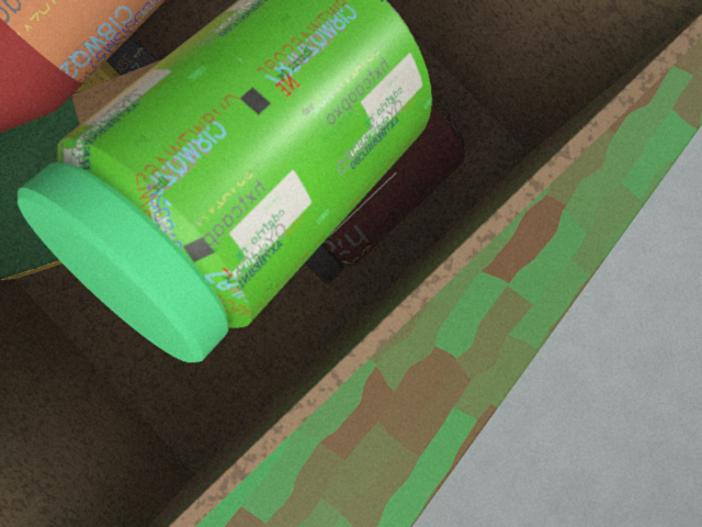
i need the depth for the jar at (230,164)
Somewhere near 0.177 metres.
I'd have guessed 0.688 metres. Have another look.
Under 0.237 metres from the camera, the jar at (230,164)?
yes
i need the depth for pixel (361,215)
The depth is 0.344 metres.
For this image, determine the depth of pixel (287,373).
The depth is 0.403 metres.
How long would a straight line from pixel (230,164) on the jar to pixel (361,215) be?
Roughly 0.171 metres in a straight line.
